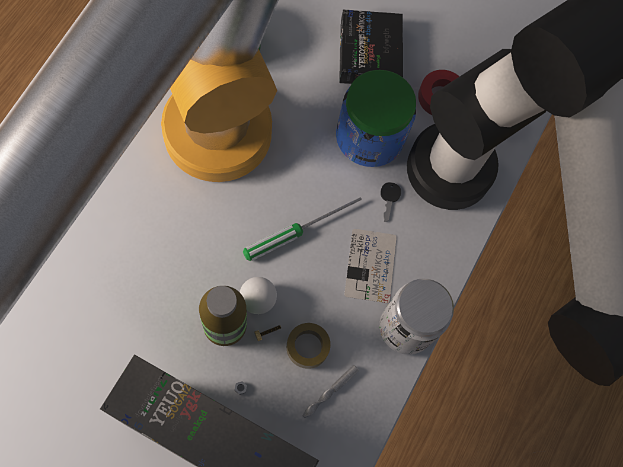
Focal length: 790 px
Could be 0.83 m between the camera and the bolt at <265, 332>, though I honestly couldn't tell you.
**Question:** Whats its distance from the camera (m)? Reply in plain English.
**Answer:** The range from the camera to the bolt at <265, 332> is 0.91 m.

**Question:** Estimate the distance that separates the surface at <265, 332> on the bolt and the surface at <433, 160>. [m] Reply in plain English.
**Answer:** The distance from the surface at <265, 332> on the bolt to the surface at <433, 160> is 0.28 m.

